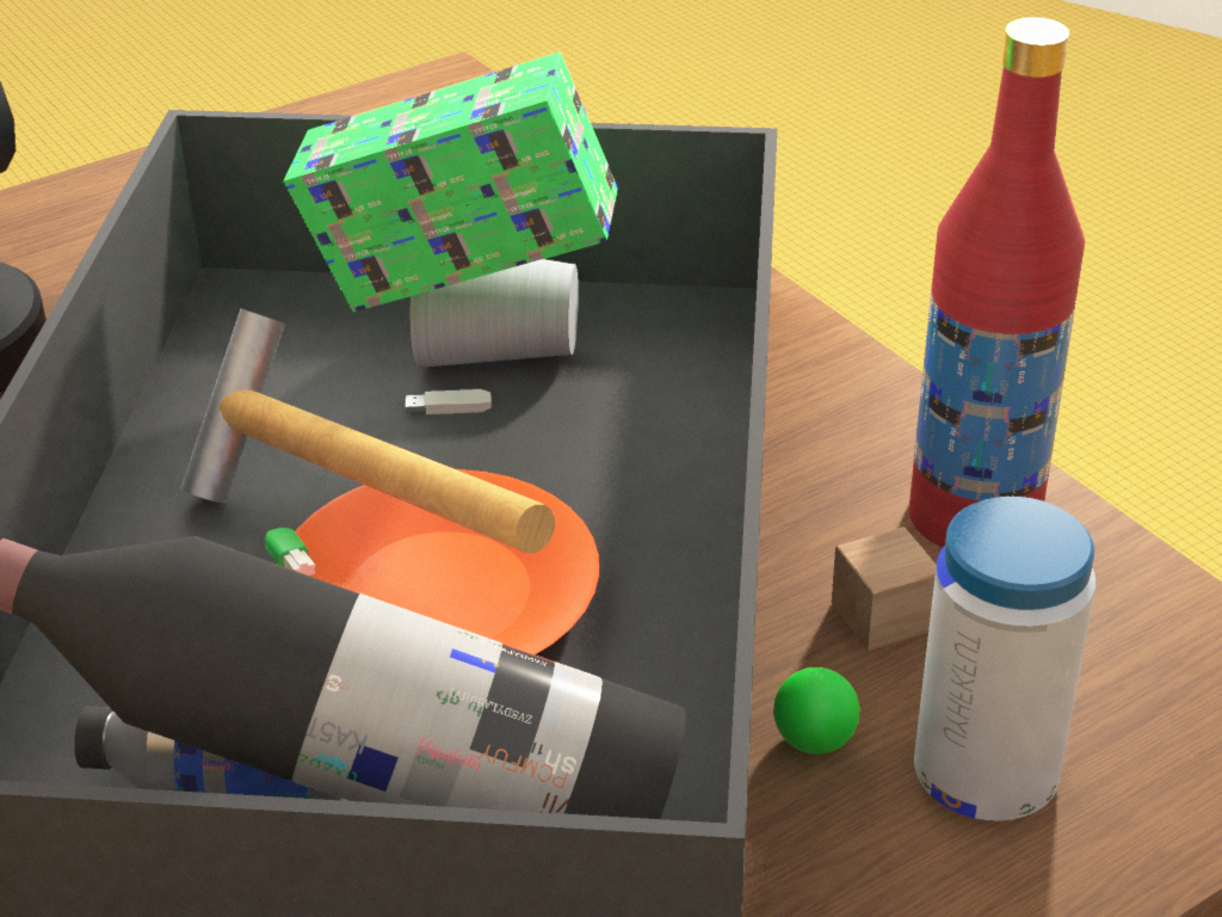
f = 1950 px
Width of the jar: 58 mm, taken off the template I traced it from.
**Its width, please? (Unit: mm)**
58 mm wide.

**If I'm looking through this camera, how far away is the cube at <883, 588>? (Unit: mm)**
849 mm from the camera.

